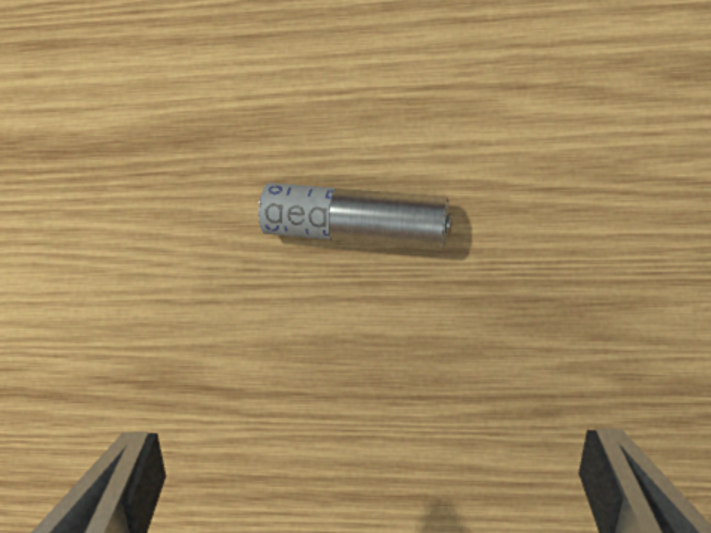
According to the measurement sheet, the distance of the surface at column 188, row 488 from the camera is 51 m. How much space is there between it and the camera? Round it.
I think there's been a mix-up: it looks like 0.21 m, not 51 m.
